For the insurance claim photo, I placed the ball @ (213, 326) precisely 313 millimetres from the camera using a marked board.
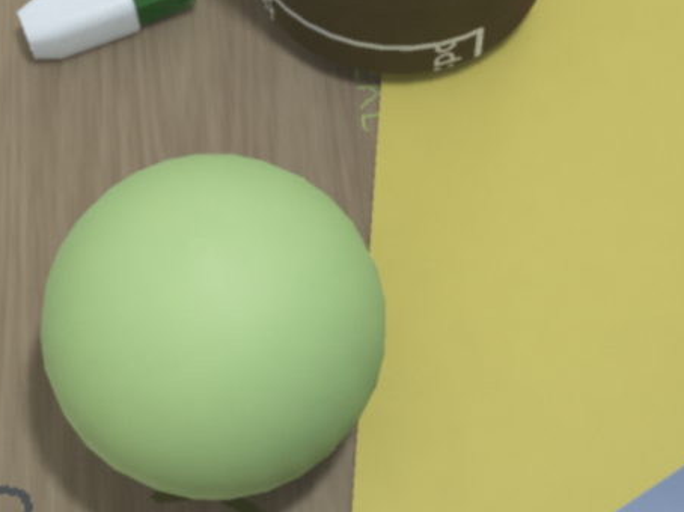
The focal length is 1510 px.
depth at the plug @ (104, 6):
425 millimetres.
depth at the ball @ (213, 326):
313 millimetres.
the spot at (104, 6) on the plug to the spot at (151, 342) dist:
145 millimetres.
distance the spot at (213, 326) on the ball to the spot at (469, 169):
126 millimetres.
